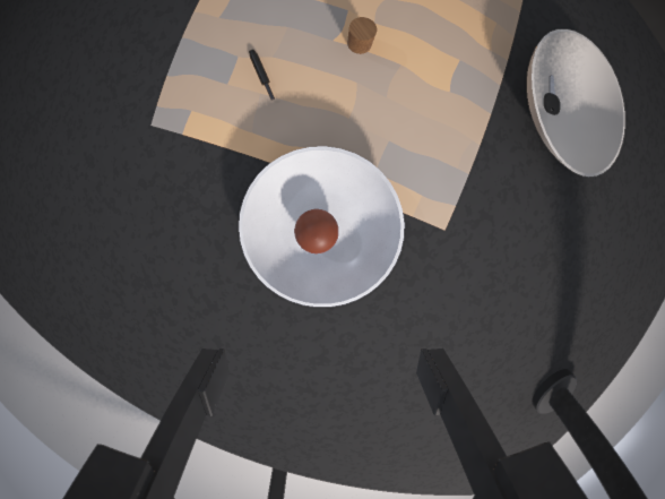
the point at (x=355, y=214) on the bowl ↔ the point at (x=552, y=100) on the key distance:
26 centimetres.
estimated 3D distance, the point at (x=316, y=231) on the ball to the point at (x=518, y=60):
29 centimetres.
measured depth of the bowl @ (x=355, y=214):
27 centimetres.
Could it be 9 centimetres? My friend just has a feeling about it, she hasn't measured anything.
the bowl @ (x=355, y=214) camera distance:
27 centimetres.
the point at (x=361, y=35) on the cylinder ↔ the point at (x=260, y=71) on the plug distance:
10 centimetres.
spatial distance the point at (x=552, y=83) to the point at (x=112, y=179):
51 centimetres.
